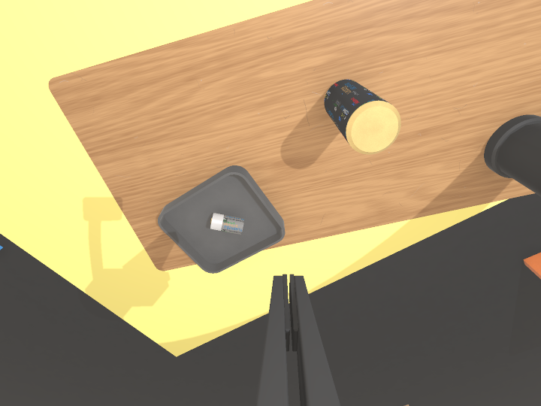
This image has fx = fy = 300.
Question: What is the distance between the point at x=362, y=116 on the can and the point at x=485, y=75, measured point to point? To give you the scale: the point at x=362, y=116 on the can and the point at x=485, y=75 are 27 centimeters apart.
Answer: 27 centimeters

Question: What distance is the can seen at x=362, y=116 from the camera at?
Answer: approximately 32 centimeters

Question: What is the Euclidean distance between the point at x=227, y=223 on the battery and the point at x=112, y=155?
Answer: approximately 22 centimeters

